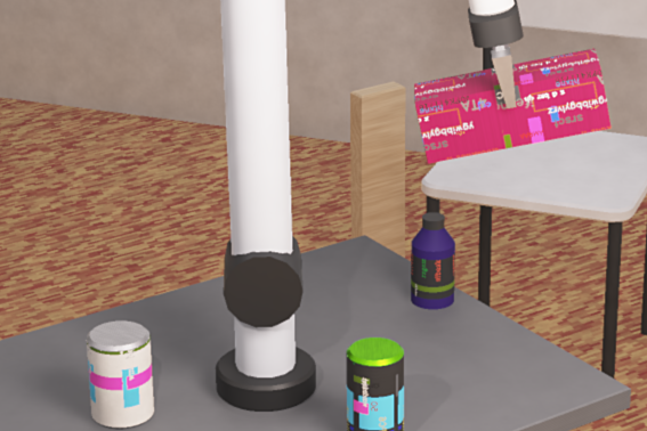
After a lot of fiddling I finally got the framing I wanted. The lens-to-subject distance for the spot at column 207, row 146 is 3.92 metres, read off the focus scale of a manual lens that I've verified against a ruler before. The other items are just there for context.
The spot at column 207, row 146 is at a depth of 3.92 metres.
